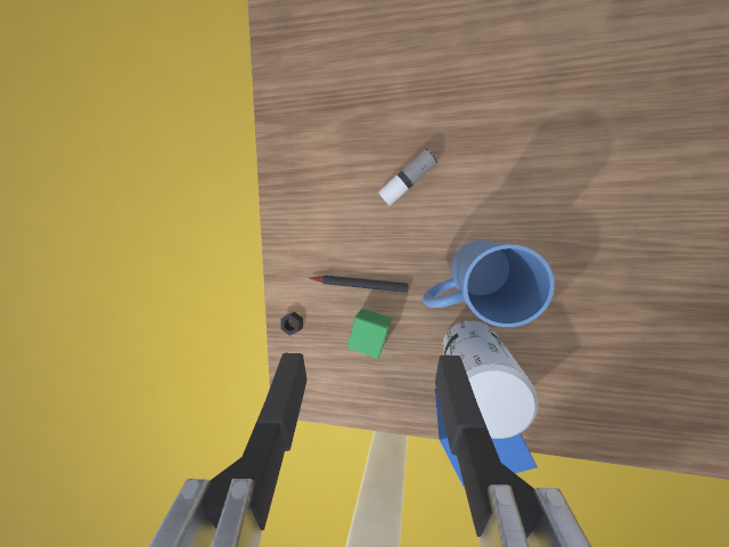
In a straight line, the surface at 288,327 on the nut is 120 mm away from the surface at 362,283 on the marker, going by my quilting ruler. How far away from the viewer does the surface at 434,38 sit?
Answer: 297 mm.
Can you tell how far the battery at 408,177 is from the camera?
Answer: 302 mm.
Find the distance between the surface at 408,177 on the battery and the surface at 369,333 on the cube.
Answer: 176 mm.
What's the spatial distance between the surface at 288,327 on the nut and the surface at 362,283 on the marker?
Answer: 120 mm.
